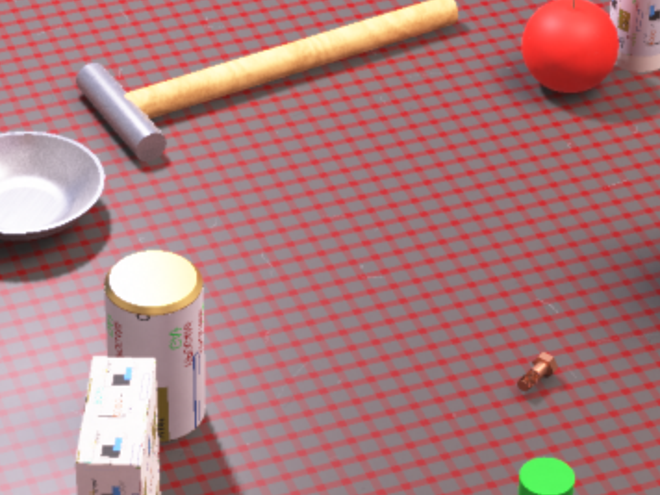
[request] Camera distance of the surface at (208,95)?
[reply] 207 centimeters.
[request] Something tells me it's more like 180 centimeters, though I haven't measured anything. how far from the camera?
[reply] 207 centimeters.
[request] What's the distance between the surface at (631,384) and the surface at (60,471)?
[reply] 41 centimeters.
